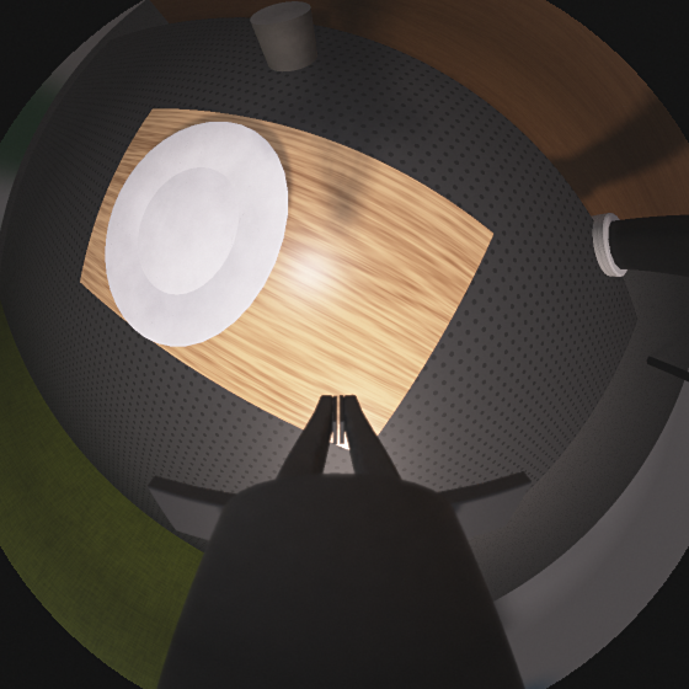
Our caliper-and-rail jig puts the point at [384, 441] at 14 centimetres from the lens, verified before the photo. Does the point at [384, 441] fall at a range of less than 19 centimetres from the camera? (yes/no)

yes

